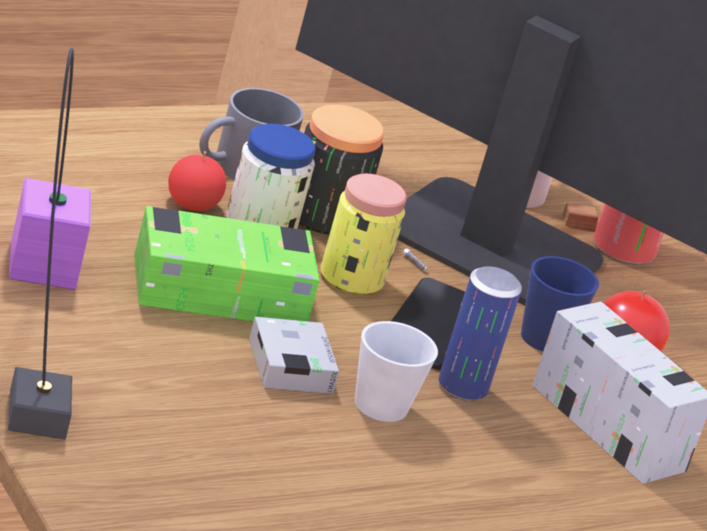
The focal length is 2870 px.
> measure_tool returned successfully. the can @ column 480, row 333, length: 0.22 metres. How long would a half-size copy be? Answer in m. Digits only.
0.11
